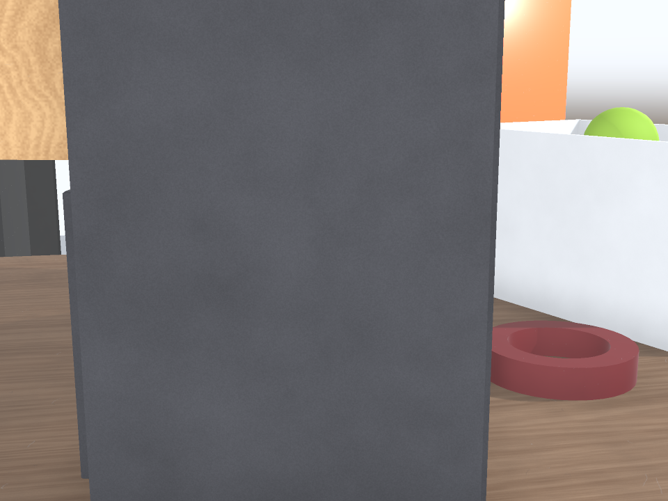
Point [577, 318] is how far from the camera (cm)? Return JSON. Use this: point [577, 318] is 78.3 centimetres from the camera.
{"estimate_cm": 78.3}
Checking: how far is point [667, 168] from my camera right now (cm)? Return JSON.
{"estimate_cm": 68.5}
